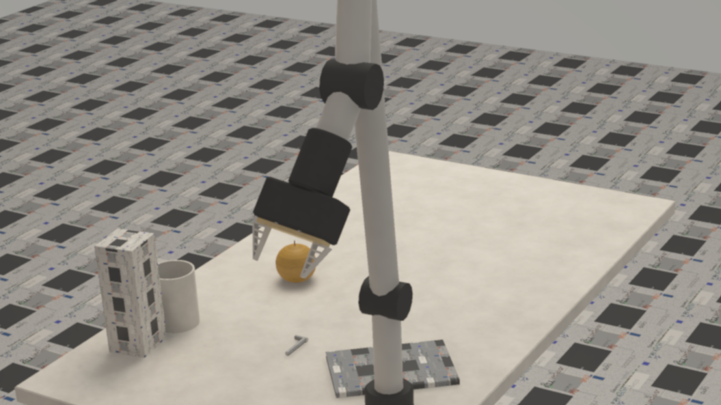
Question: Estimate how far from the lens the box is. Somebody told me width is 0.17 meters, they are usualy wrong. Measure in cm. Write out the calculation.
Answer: Actual span ≈ 9.6 cm
Opposite edges: (101, 296), (160, 289)
Span in the image = √((160 - 101)² + (296 - 289)²) = 59 px
Focal length ≈ 1370 px
Distance from the camera = focal length · actual span / span in the image = 1370 · 9.6 / 59 = 222.9 cm
